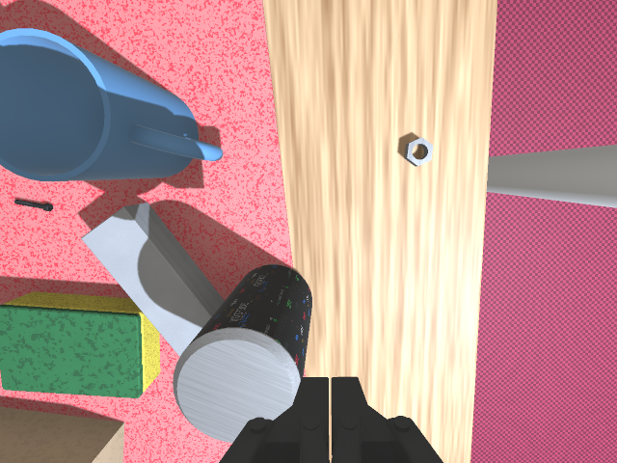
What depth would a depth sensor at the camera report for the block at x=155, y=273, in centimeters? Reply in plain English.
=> The block at x=155, y=273 is at a depth of 25.4 cm.
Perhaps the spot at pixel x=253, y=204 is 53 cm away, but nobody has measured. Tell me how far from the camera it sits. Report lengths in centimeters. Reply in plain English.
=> In camera coordinates, the spot at pixel x=253, y=204 has a depth of 27.3 cm.
